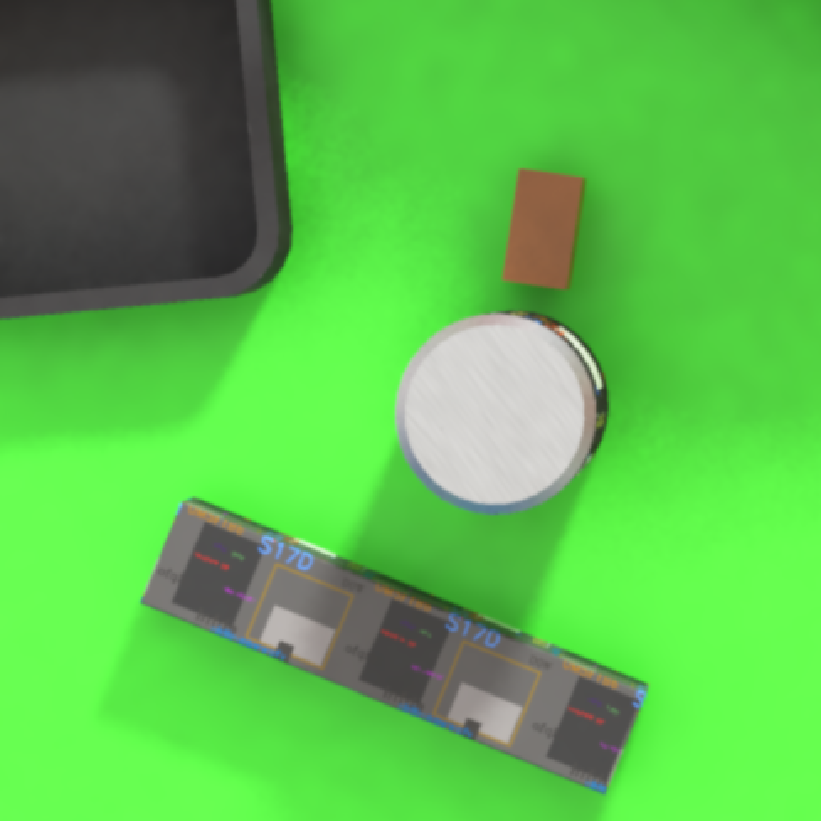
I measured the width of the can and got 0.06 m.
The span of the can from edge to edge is 0.06 m.
